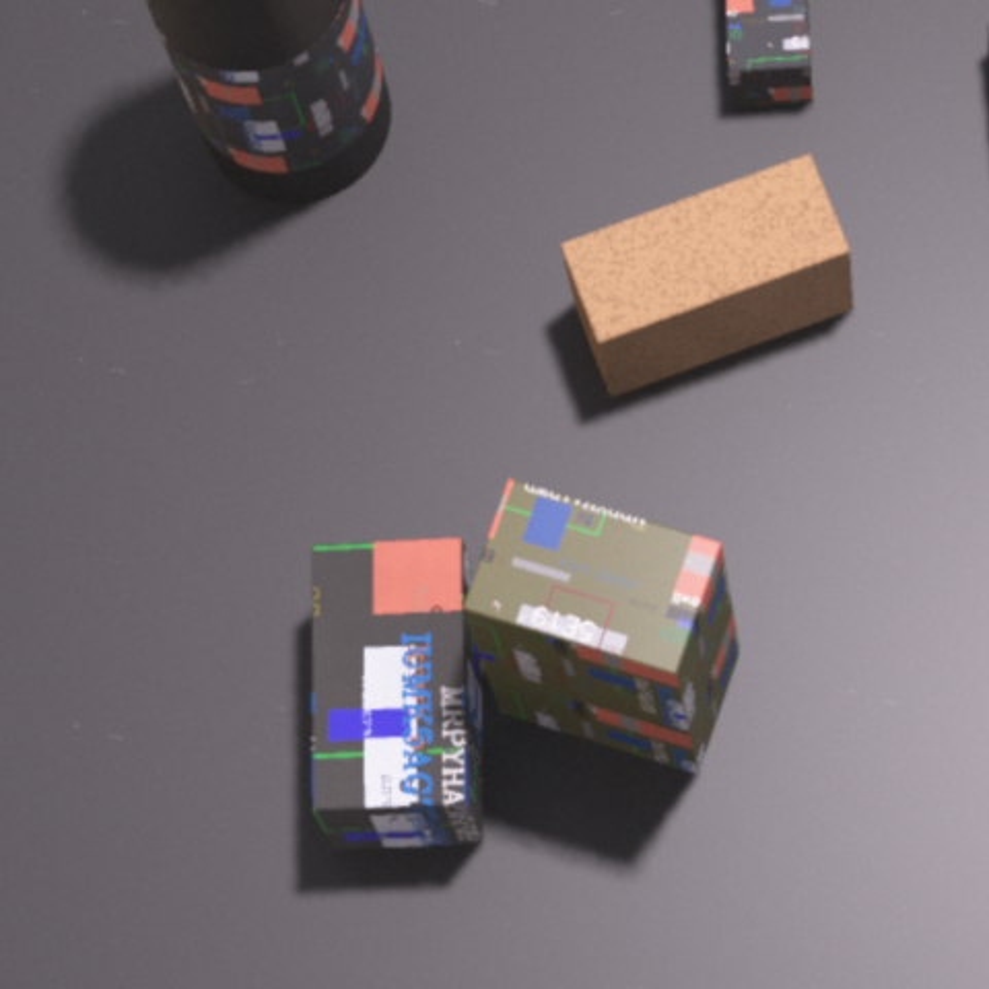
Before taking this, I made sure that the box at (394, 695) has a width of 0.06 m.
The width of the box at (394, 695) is 0.06 m.
